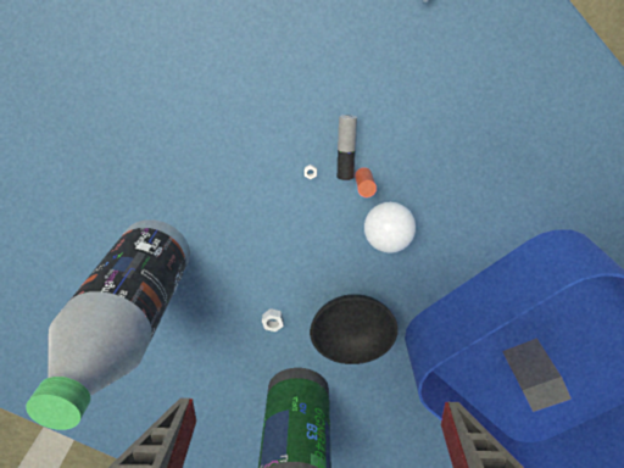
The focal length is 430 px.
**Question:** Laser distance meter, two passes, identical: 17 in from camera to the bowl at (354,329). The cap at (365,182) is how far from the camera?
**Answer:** 12.9 in

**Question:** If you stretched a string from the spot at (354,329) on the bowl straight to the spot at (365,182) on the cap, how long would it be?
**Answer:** 6.8 in

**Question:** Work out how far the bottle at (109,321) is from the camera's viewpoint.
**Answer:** 10.7 in

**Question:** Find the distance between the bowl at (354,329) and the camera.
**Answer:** 17 in

